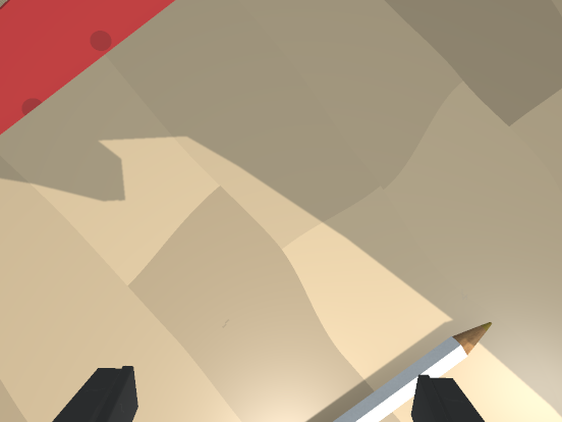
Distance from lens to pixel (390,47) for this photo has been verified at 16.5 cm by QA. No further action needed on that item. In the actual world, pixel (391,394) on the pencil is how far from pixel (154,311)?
8.8 cm
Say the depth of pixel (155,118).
15.2 cm
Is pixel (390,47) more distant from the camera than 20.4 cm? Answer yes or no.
no
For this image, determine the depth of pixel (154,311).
15.1 cm
